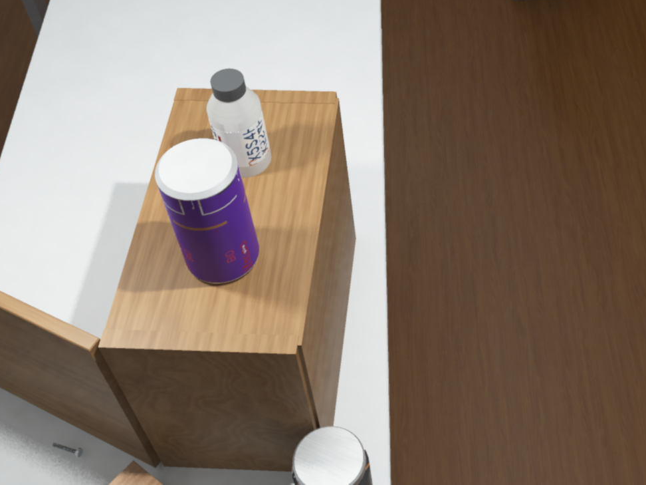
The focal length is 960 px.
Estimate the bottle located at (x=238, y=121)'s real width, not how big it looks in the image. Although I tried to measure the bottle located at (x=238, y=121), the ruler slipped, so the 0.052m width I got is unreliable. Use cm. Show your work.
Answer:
Distance ≈ 87.4 cm
Endpoints: (212, 129), (263, 116)
Apparent span = √((263 - 212)² + (129 - 116)²) = 53 px
Real span = distance × apparent span / focal length = 87.4 × 53 / 960 = 4.8 cm
